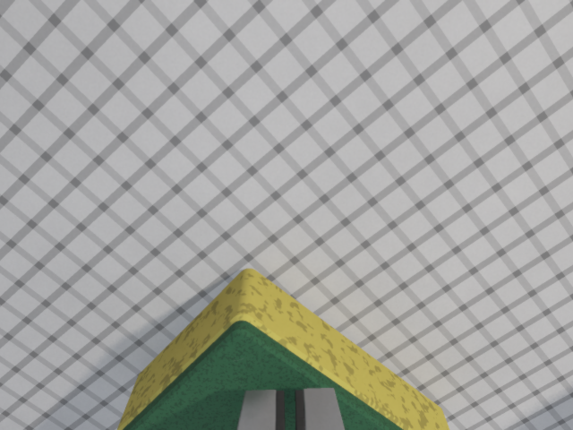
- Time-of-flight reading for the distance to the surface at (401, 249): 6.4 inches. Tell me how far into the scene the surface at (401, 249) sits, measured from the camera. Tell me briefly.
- Using the given value, 6.4 inches.
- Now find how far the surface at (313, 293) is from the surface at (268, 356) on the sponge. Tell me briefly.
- It comes to 1.5 inches.
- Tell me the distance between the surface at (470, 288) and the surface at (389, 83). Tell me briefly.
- 3.2 inches
